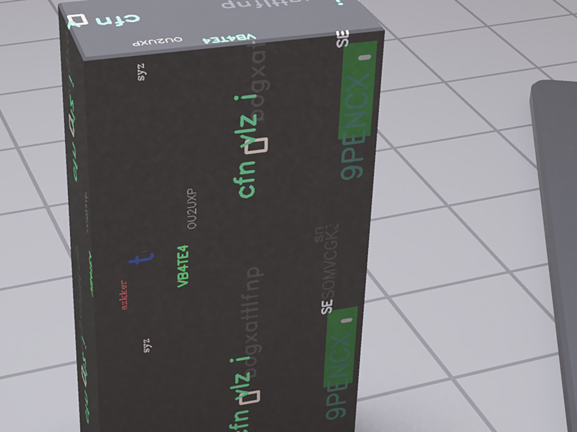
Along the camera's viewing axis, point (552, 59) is 83cm out.
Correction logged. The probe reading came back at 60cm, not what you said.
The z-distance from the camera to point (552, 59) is 60cm.
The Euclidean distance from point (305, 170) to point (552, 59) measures 30cm.
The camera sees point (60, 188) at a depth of 50cm.
